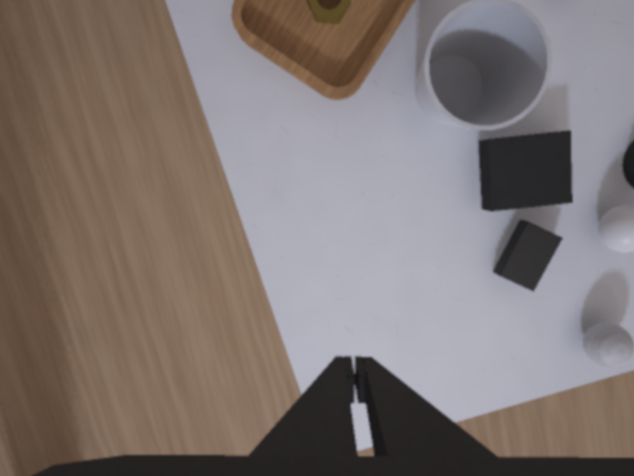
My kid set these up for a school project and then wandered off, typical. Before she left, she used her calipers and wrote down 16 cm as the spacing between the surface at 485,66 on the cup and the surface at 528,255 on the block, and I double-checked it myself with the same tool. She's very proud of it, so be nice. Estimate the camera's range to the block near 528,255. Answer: 41.8 cm
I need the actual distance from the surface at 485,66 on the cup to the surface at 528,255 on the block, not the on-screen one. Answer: 16 cm
